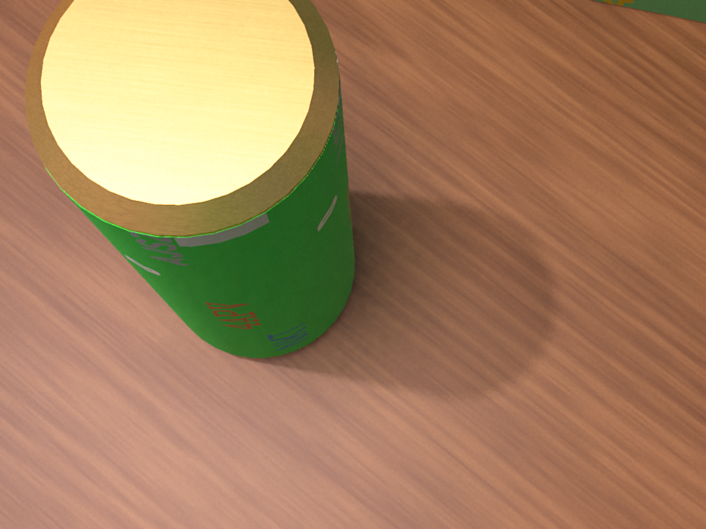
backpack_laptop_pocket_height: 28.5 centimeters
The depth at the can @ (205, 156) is 17.1 centimeters.
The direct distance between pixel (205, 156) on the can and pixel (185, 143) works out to 0.4 centimeters.
